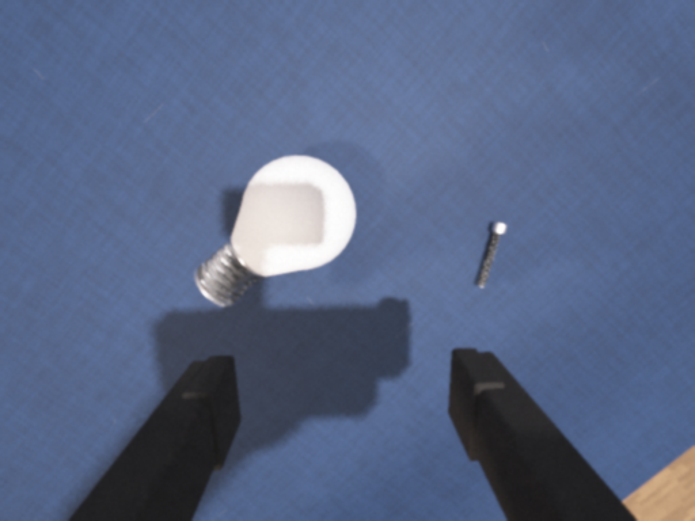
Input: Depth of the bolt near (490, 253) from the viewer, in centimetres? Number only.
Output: 19.4
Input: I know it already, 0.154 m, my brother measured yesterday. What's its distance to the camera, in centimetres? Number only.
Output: 15.4
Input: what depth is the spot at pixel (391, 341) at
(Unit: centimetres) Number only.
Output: 16.7
